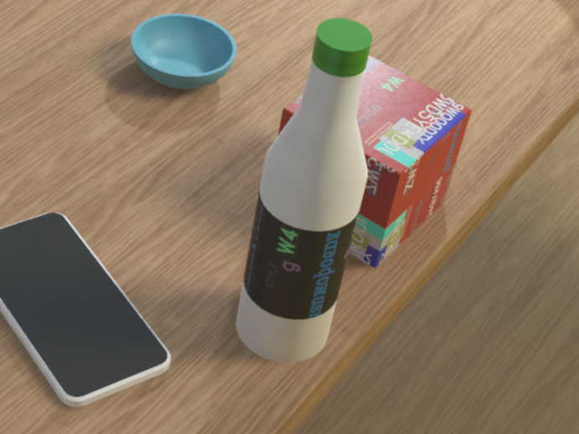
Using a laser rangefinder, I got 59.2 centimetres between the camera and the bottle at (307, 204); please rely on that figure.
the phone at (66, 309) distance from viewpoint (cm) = 65.8
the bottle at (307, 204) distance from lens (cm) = 59.2
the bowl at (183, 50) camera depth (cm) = 83.2
